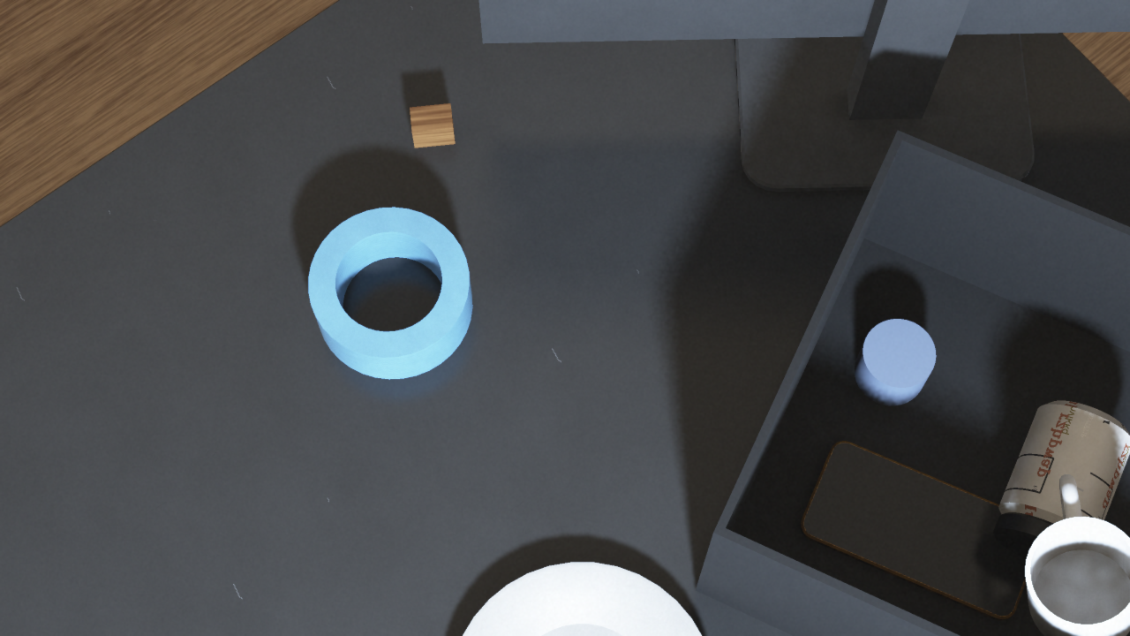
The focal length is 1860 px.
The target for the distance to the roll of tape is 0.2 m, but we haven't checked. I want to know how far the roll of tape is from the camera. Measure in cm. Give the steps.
True span ≈ 11.2 cm
Edge pixels: (313, 309), (469, 276)
Span in the image = √((469 − 313)² + (309 − 276)²) = 159 px
Depth = focal length × true span / span in the image = 1860 × 11.2 / 159 = 131.0 cm
